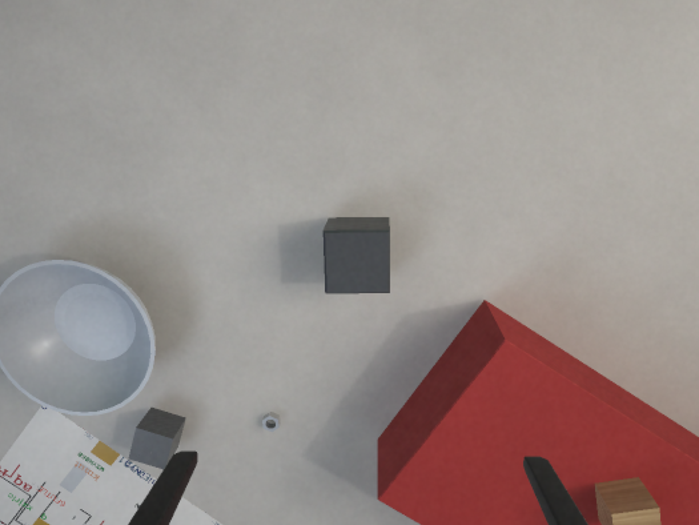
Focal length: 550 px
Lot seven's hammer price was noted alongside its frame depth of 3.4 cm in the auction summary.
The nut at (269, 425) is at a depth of 44 cm.
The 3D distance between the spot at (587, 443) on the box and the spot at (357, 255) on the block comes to 19 cm.
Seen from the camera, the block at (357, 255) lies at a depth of 36 cm.
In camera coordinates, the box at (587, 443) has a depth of 36 cm.
